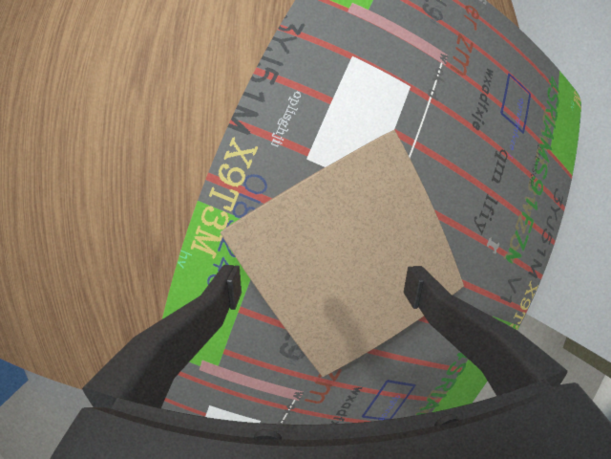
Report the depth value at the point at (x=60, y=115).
~0.201 meters
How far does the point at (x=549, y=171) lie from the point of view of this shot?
~0.265 meters
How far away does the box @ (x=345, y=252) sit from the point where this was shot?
~0.222 meters
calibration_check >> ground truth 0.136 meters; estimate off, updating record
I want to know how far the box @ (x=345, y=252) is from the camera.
0.136 meters
